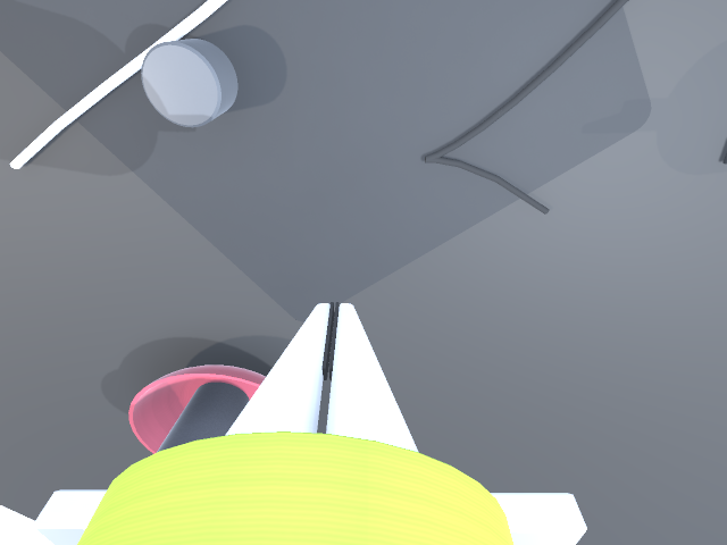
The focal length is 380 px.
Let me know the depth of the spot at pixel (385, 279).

Around 257 mm

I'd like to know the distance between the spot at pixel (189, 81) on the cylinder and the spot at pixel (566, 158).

Around 195 mm

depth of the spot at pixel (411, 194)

Around 222 mm

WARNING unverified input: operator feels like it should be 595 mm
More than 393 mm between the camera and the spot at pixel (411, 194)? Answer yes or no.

No

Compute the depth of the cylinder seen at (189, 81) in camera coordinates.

Around 164 mm

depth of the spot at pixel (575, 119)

Around 197 mm

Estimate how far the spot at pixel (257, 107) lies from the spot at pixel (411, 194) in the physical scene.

Around 96 mm

